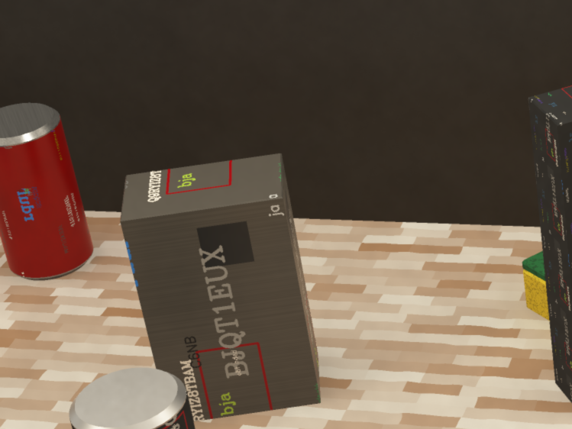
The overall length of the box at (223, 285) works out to 17 centimetres.
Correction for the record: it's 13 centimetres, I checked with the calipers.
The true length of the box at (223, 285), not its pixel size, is 13 centimetres.
